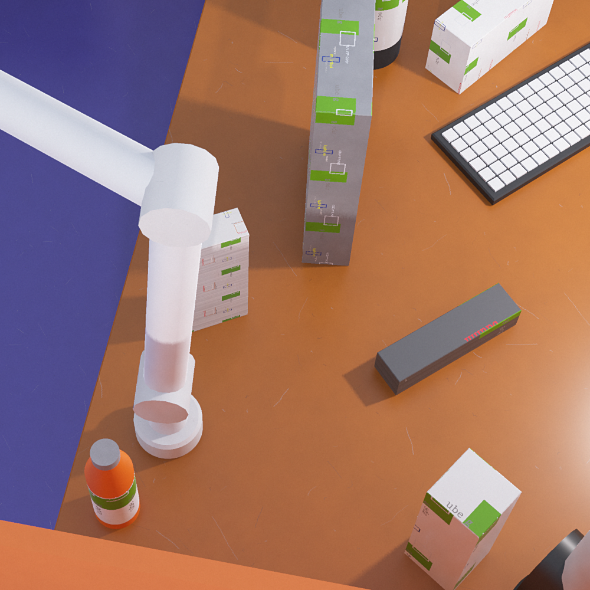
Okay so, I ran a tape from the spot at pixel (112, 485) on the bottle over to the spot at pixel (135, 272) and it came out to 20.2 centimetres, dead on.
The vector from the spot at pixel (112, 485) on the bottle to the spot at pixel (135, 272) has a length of 20.2 centimetres.
